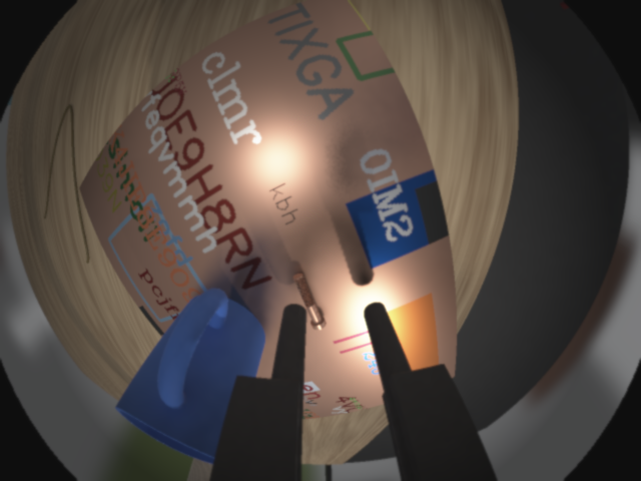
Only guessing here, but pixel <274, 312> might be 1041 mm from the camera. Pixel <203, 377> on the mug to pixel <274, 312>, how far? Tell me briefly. It's about 64 mm.
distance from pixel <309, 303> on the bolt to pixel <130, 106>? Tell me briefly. 176 mm or so.
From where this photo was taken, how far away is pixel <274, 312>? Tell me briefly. I'd estimate 129 mm.
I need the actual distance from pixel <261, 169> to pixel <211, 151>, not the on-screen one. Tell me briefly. approx 30 mm
